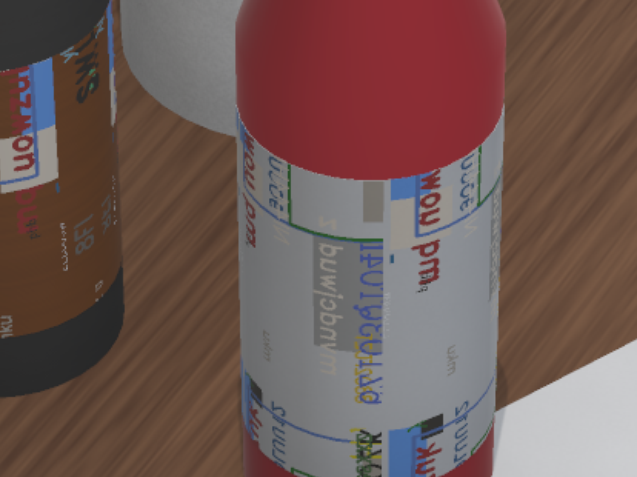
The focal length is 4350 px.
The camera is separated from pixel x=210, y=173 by 34.2 in.
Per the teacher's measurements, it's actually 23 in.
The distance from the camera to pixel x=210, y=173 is 23 in.
